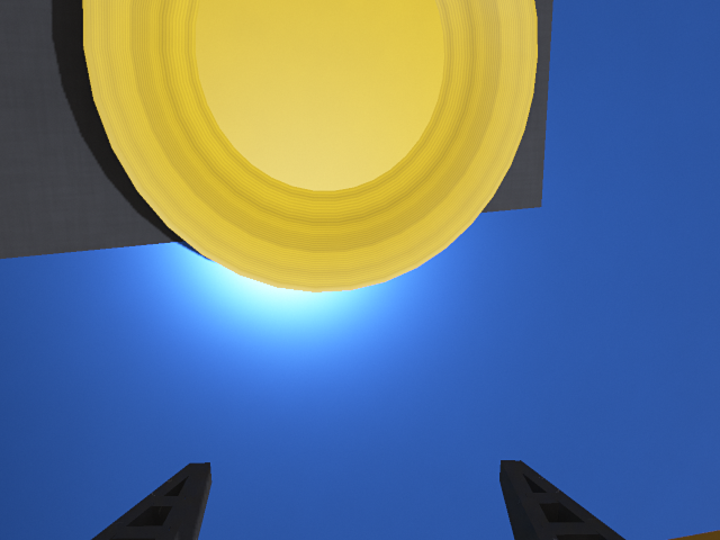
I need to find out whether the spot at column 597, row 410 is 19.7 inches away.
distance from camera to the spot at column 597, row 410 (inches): 22.2
